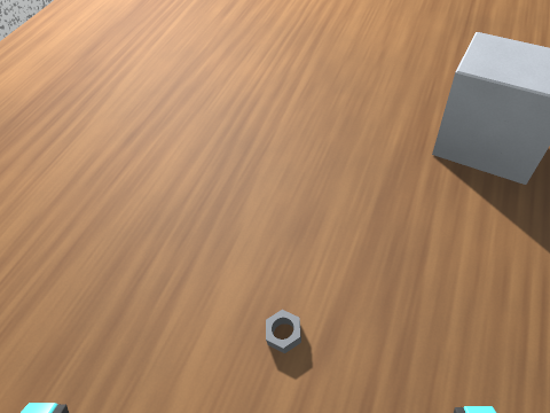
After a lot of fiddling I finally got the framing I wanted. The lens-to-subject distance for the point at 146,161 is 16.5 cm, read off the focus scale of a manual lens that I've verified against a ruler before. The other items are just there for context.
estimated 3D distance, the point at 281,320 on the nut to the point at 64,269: 7.4 cm.
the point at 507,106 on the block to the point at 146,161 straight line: 12.8 cm.
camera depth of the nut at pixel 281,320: 11.8 cm.
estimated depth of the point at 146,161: 16.5 cm.
